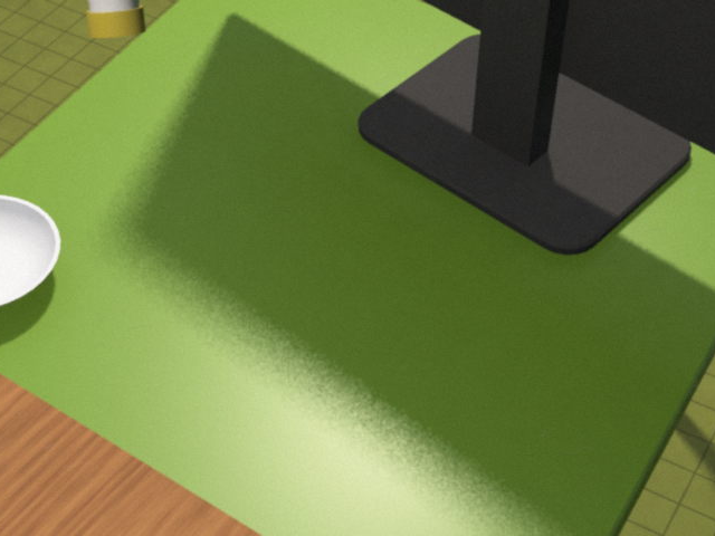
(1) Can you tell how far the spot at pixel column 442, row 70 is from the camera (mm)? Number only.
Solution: 1165
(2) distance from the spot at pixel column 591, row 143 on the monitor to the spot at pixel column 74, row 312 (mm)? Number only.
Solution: 411
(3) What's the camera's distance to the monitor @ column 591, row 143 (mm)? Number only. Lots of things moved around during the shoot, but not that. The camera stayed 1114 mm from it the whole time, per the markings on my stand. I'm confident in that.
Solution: 1114
